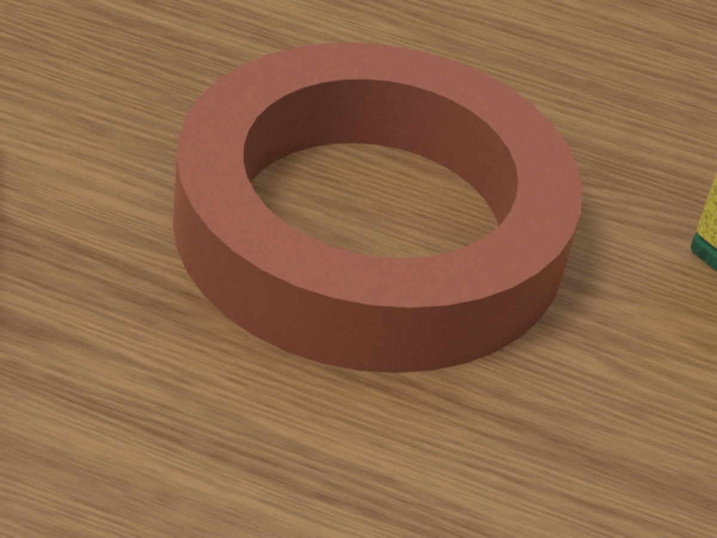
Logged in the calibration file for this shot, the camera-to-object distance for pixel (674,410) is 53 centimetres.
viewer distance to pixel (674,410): 53 centimetres.
